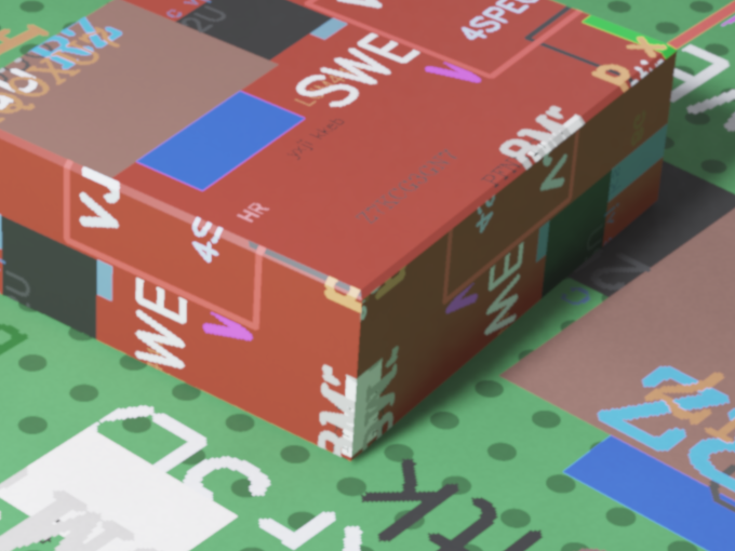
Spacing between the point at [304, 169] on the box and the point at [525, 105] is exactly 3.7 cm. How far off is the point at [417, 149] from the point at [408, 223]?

Approx. 1.9 cm.

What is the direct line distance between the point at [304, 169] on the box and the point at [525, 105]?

3.7 cm.

